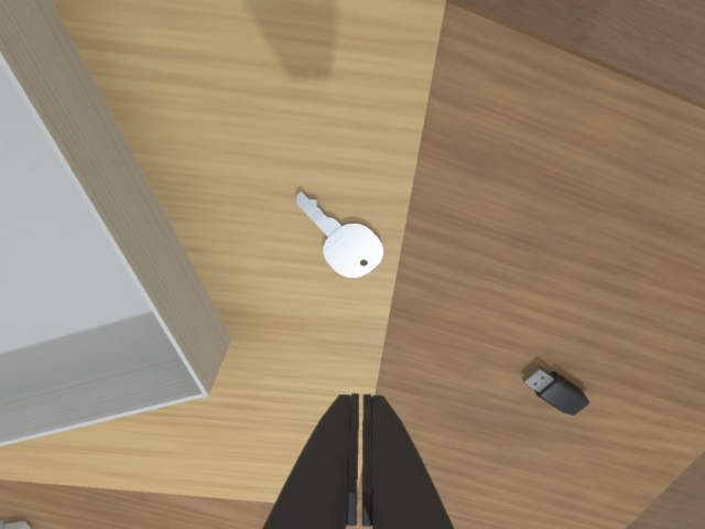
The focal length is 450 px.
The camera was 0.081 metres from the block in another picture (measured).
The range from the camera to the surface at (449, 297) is 0.233 metres.
